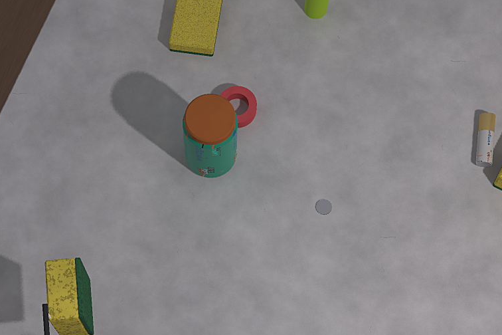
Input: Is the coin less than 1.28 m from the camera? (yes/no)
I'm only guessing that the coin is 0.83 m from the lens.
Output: No.
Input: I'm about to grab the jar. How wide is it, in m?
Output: 0.07
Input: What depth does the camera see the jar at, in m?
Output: 1.42
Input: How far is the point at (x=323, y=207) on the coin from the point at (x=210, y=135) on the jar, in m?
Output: 0.21
